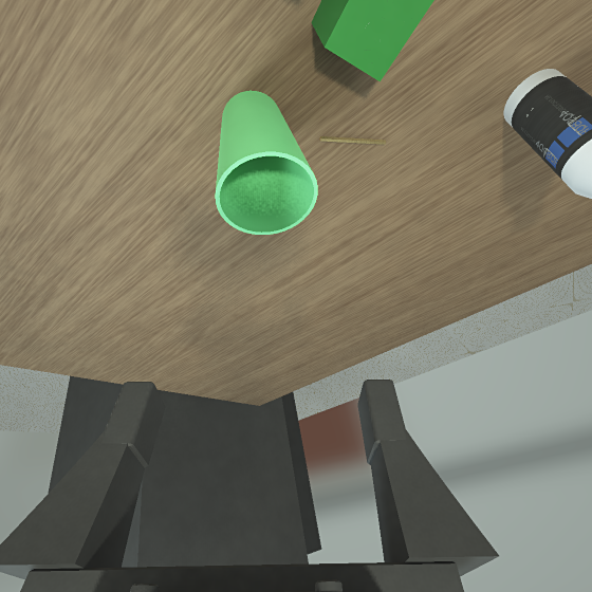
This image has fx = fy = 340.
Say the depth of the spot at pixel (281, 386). 0.924 m.
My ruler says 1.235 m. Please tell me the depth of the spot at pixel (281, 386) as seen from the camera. 1.235 m.
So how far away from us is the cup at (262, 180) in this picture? 0.405 m.
